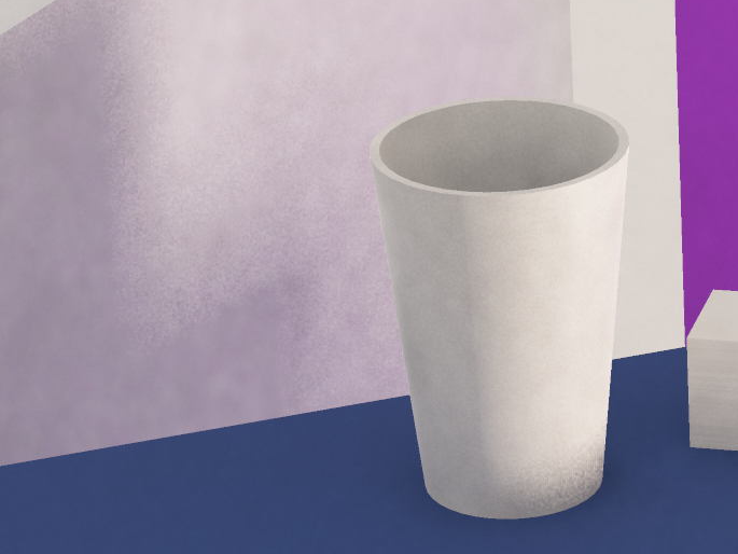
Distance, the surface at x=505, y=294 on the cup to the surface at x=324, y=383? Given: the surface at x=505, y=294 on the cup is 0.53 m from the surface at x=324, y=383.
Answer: 0.53 m.
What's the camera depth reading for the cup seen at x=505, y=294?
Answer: 1.34 m.
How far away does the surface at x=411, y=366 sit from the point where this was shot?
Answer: 1.37 m.
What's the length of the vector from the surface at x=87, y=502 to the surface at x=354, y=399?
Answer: 0.5 m.
